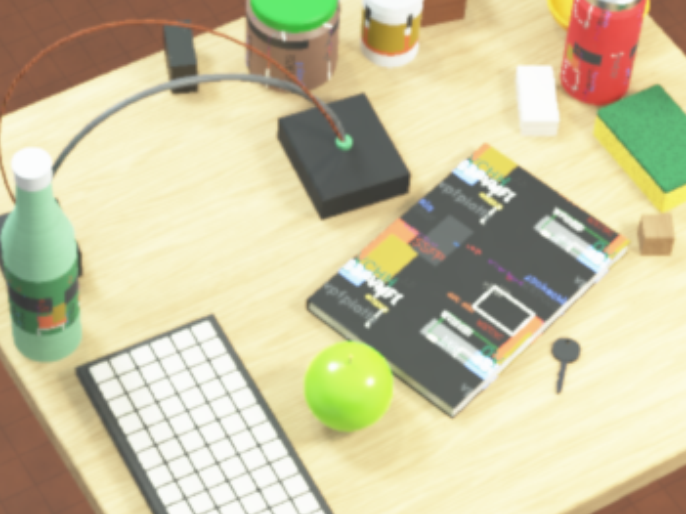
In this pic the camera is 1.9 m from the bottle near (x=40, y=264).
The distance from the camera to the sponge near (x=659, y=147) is 2.14 m.
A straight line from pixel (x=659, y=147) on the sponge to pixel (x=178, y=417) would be 0.51 m long.
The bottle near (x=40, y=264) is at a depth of 1.9 m.
